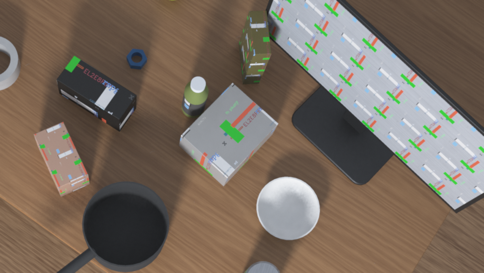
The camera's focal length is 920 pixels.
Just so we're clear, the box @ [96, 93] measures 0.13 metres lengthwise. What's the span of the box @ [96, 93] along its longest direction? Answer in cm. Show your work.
Real span = 13.0 cm (your figure)
So the length is 13.0 cm.
